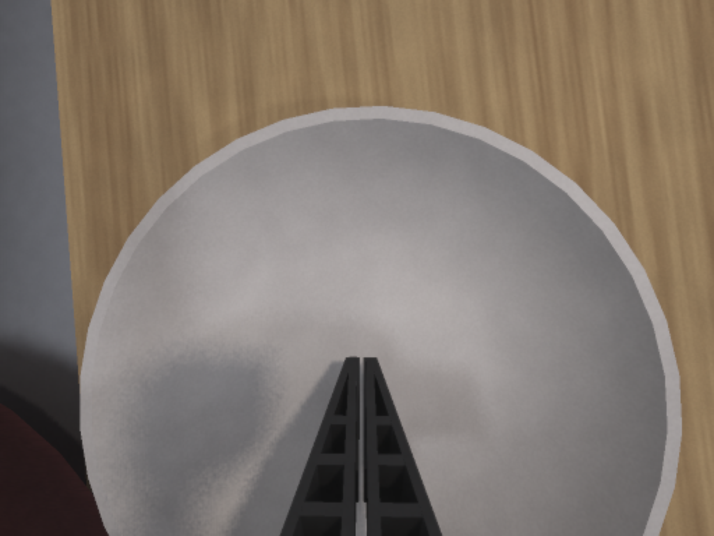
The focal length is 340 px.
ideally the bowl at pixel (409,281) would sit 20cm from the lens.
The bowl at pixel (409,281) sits 11cm from the camera.
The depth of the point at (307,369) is 11cm.
